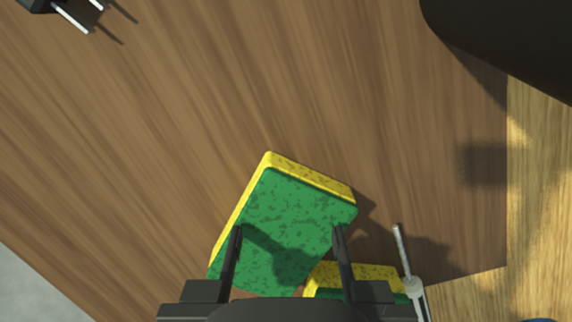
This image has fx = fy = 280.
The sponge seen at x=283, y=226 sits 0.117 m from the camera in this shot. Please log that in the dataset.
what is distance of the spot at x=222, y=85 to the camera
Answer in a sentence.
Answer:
The camera is 0.107 m from the spot at x=222, y=85.
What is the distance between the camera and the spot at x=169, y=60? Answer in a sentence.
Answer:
The depth is 0.102 m.
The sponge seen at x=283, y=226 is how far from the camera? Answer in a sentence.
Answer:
The depth is 0.117 m.
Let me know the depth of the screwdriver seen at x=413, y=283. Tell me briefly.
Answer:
Depth: 0.151 m.
